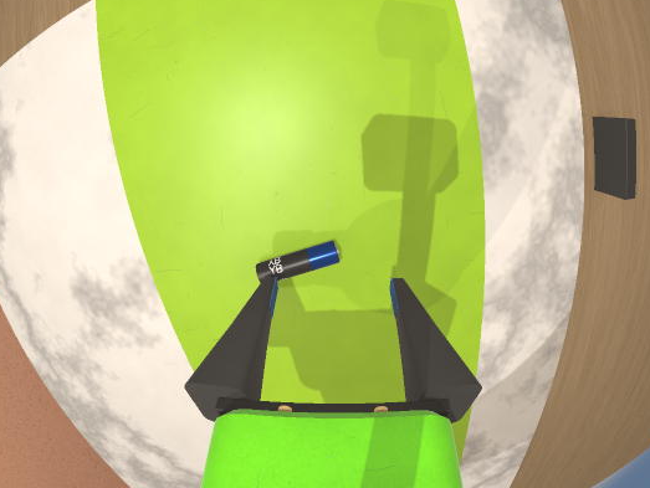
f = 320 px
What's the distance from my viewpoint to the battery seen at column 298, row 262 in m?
0.188 meters
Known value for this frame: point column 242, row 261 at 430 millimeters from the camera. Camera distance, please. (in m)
0.43 meters
